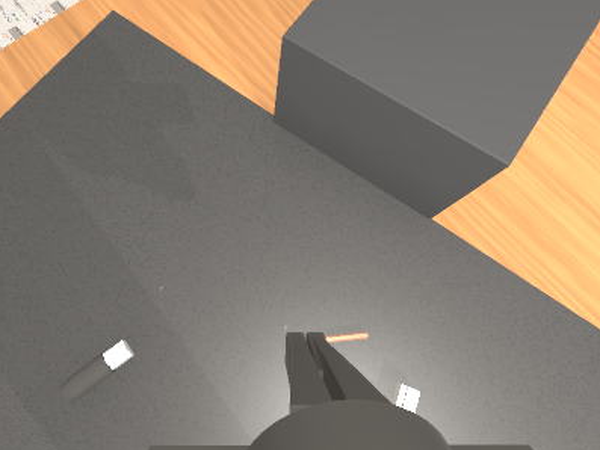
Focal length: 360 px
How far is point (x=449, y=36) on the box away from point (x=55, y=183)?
0.274 m
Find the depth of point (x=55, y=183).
0.244 m
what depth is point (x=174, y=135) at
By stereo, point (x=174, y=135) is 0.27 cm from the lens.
About 0.271 m, going by the photo. Is 0.27 cm a typo?
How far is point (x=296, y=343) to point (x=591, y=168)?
0.28 m
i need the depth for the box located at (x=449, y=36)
0.221 m
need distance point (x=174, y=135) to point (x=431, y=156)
0.181 m
